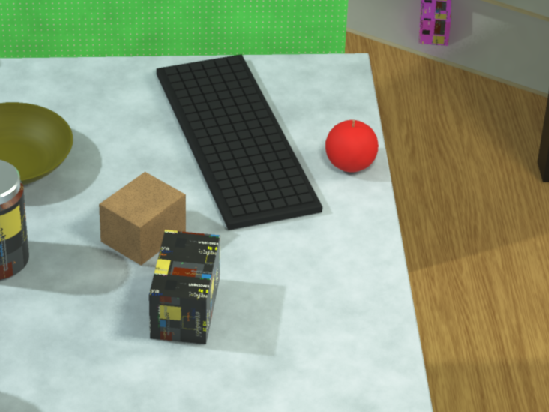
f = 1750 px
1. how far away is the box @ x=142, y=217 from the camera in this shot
2.2 m
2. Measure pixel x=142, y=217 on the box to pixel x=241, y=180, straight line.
0.19 m
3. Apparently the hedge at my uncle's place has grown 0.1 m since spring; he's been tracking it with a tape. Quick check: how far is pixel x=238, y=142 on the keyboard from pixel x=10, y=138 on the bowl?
0.31 m
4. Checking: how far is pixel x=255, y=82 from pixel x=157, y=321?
0.52 m
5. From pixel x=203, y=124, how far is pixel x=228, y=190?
0.15 m
